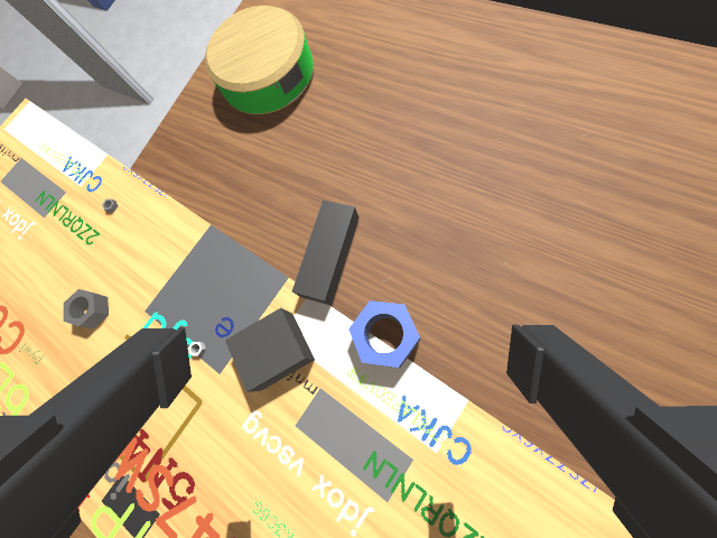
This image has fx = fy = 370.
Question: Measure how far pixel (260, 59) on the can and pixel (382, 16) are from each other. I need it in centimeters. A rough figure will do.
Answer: 12 cm.

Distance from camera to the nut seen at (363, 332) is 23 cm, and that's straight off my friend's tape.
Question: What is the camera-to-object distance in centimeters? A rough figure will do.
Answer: 23 cm.

